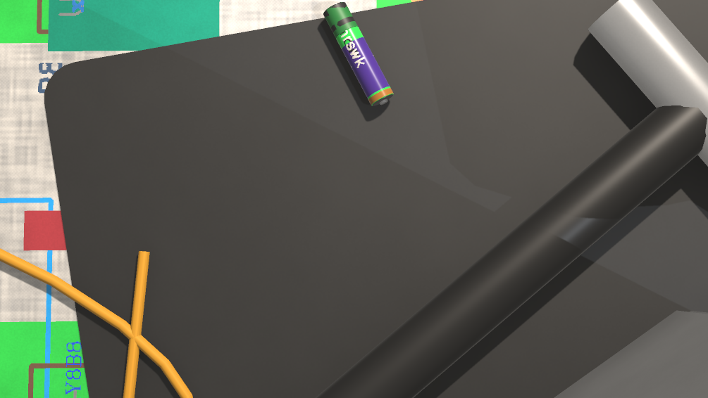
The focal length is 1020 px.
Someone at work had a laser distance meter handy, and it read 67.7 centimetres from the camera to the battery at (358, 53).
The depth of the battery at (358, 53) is 67.7 centimetres.
